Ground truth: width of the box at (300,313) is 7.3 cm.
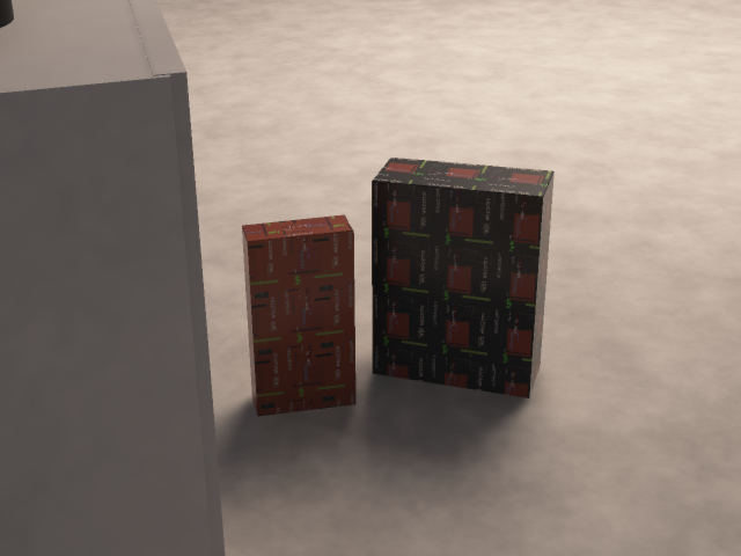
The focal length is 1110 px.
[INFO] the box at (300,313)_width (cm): 7.3
